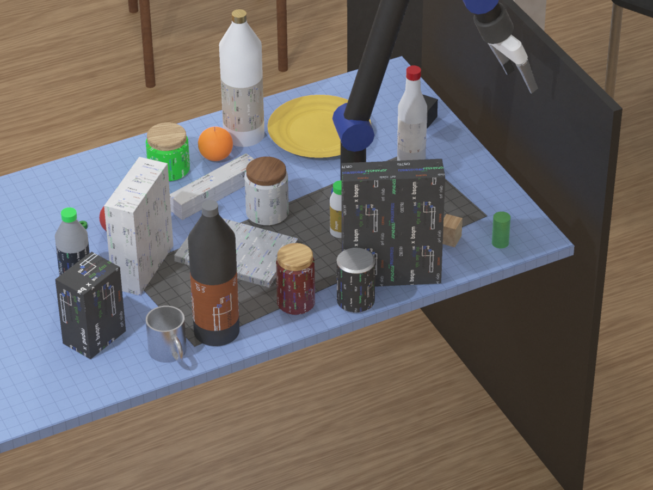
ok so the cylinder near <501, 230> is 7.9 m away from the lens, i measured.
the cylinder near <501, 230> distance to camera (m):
7.9
